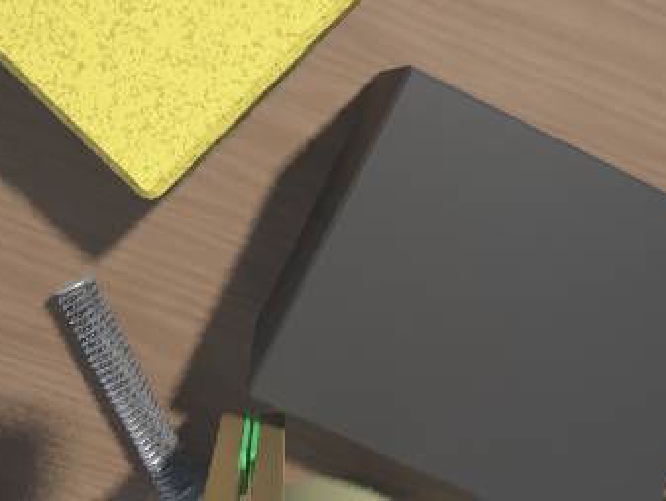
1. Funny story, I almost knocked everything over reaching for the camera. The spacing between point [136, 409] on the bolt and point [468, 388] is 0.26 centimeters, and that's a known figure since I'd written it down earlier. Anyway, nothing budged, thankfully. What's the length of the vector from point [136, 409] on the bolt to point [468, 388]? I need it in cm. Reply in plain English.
Roughly 7.5 centimeters. The 0.26 centimeters figure must have the wrong number or unit.
